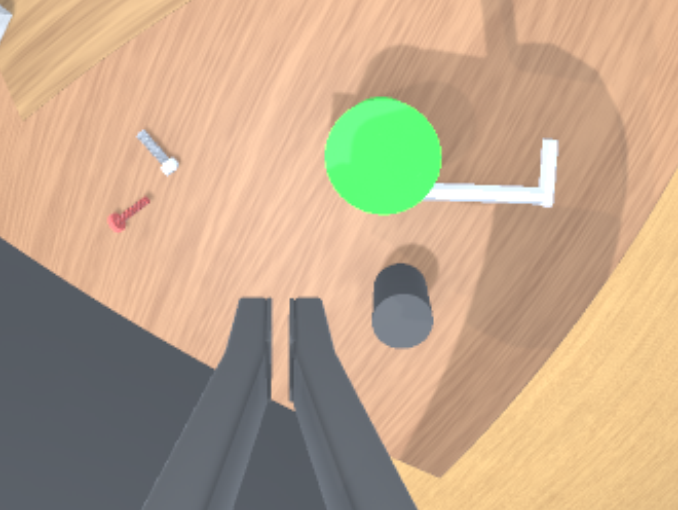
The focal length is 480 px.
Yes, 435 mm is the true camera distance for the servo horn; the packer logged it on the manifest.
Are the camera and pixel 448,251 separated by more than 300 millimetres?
no
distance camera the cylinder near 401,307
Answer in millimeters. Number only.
223
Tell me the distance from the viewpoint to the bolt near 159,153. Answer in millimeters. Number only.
242
